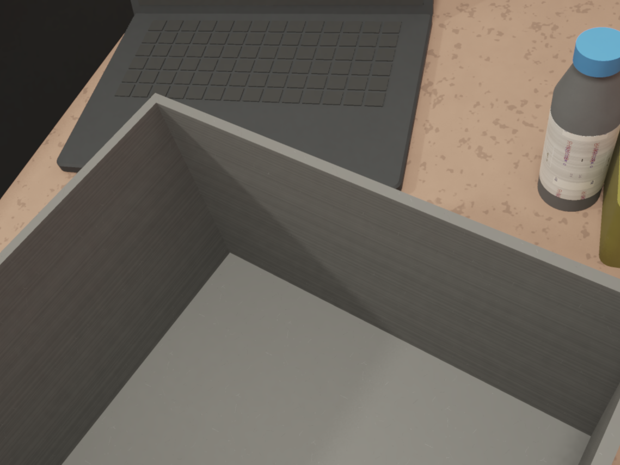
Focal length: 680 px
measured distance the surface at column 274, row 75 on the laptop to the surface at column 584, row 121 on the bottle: 29.9 cm
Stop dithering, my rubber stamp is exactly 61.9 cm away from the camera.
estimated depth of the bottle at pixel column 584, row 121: 43.2 cm
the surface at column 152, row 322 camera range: 48.6 cm
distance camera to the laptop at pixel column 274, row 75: 63.1 cm
